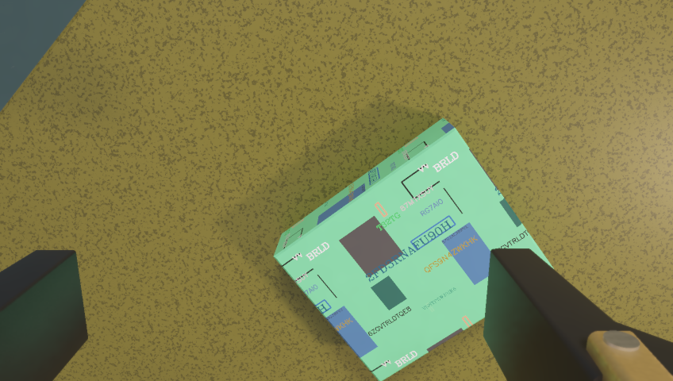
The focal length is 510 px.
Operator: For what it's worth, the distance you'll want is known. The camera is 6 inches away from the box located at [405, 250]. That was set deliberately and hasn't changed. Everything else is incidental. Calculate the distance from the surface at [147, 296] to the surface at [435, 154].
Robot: It comes to 4 inches.
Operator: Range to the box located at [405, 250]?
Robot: The stated value is 6 inches.
